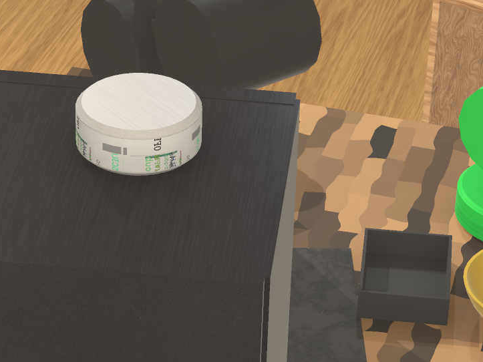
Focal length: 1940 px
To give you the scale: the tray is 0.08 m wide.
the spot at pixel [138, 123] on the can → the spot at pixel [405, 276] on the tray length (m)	0.55
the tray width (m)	0.08
